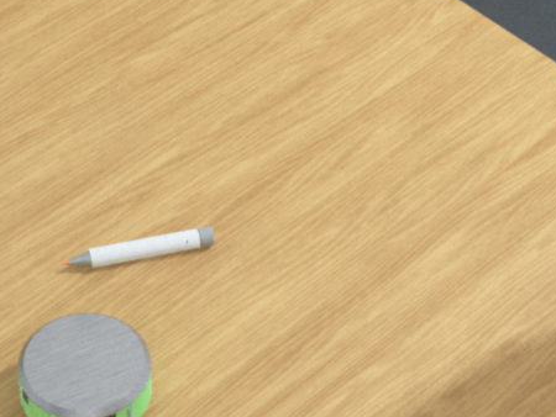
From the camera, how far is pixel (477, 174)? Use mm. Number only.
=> 1210
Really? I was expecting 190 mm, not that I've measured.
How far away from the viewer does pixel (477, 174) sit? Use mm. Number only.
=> 1210
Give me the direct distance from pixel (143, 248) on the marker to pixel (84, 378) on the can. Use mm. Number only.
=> 136
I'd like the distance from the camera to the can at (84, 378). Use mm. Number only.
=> 1021
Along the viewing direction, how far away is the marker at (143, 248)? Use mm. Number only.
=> 1127
